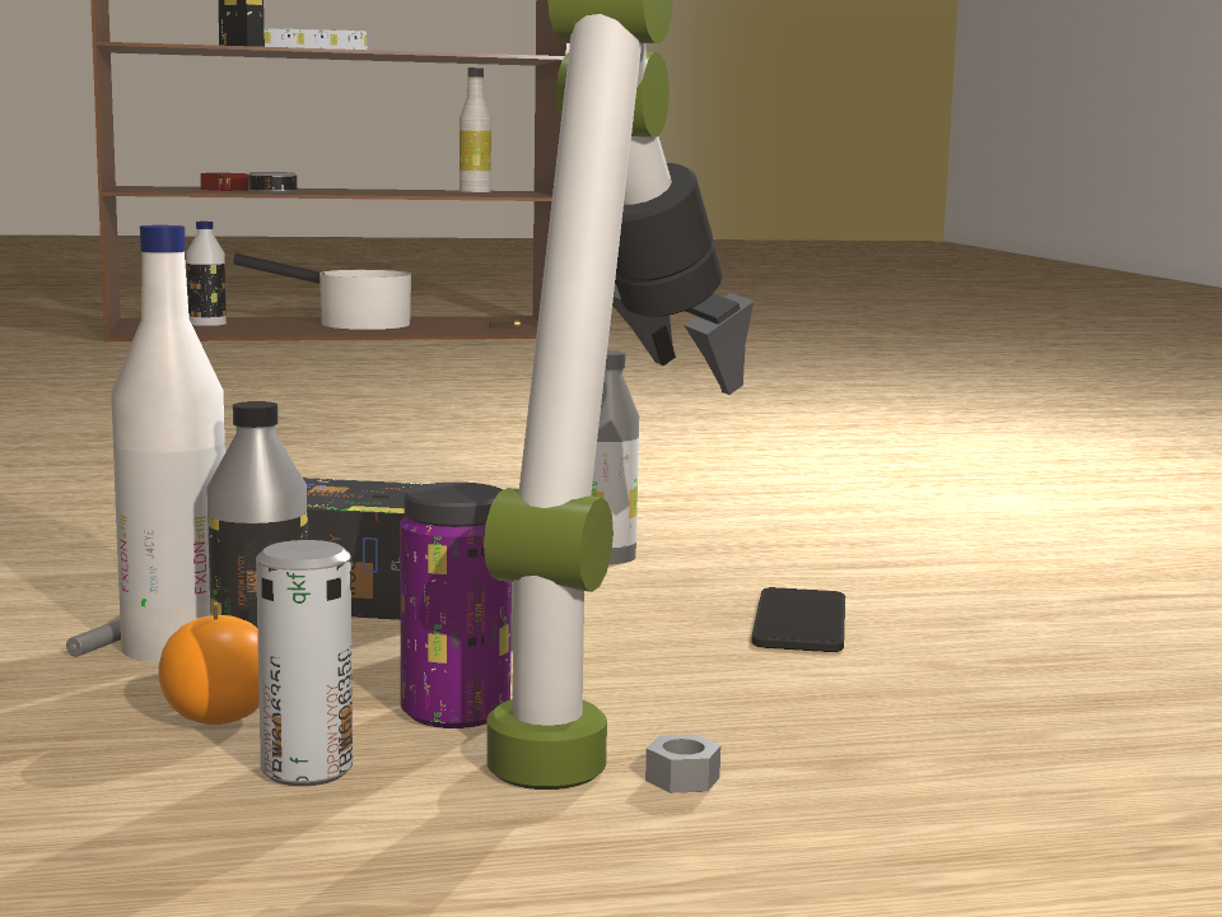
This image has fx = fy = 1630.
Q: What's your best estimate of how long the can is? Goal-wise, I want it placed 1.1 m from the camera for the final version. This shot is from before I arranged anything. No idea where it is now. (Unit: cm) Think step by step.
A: Depth: about 93.1 cm
Opposite edges: (303, 540), (306, 785)
Size in pixels = sqrt((306 - 303)^2 + (785 - 540)^2) = 245 px
Actual size = depth * size in pixels / focal length = 93.1 * 245 / 1630 = 14.0 cm
